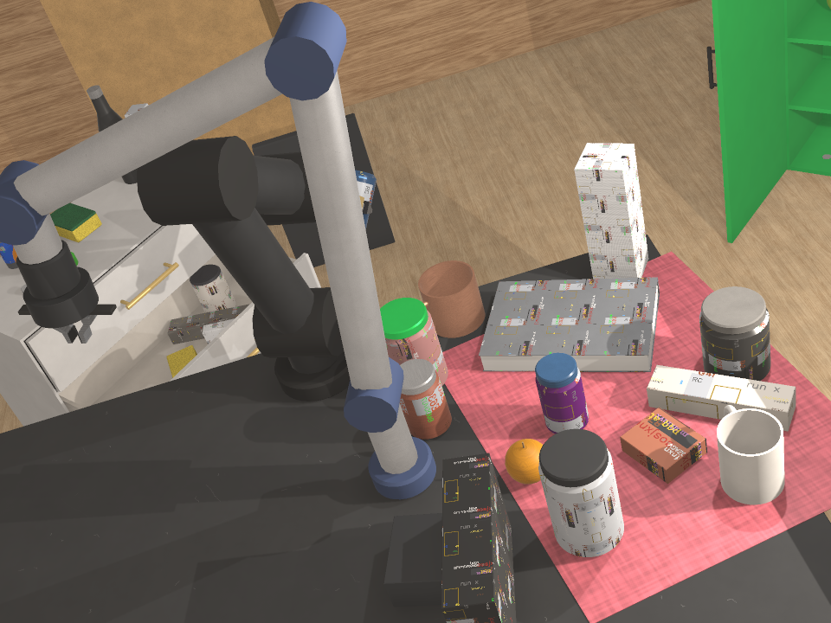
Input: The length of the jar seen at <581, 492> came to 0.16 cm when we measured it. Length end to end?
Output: I think there's been a mix-up: it looks like 0.16m, not 0.16 cm.
